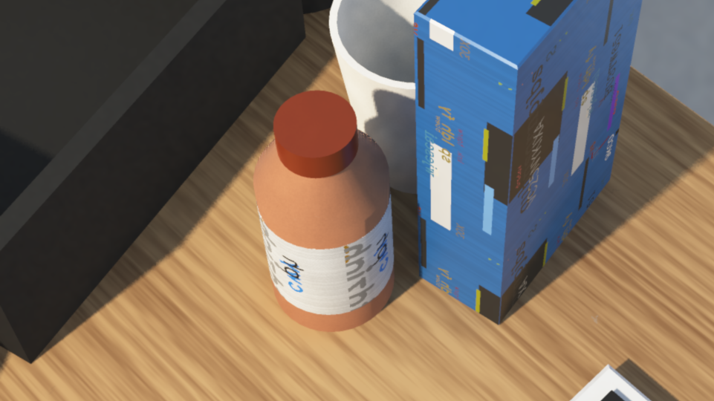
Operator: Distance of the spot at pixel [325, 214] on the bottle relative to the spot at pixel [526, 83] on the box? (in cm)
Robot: approx 10cm
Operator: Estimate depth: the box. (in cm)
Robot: It's about 46cm away.
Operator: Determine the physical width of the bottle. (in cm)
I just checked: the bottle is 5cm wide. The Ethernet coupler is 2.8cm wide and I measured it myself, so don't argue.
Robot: 5cm wide.
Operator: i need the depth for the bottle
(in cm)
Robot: The camera is 51cm from the bottle.
